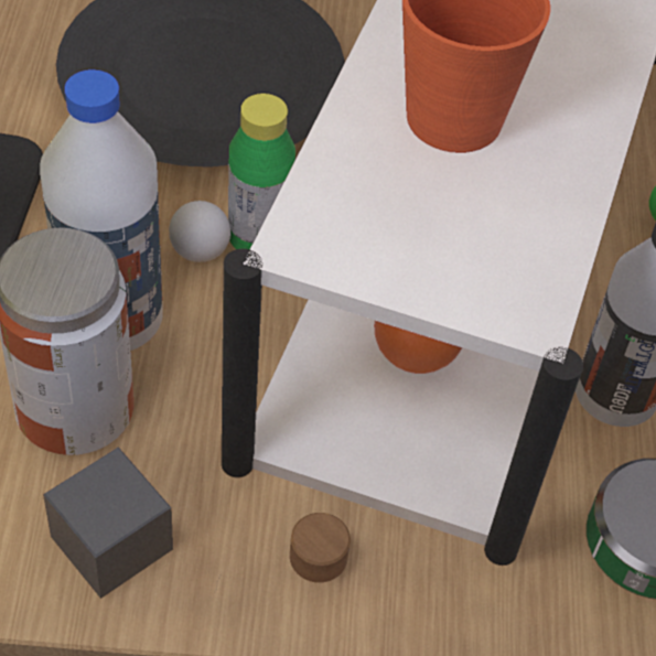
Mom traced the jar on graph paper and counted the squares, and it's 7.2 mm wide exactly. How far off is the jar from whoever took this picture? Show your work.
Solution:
7.2 mm can't be right, so I'll go by the picture.
Physical size: about 7.2 cm
Opposite edges: (4, 351), (128, 330)
Size in pixels = sqrt((128 - 4)^2 + (351 - 330)^2) = 126 px
Focal length: about 1430 px
Depth = focal length * physical size / size in pixels = 1430 * 7.2 / 126 = 81.7 cm
